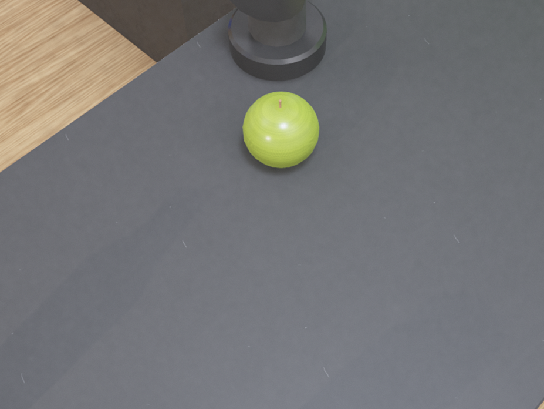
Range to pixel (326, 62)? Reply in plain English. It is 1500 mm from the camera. 1500 mm, going by the figure you gave.
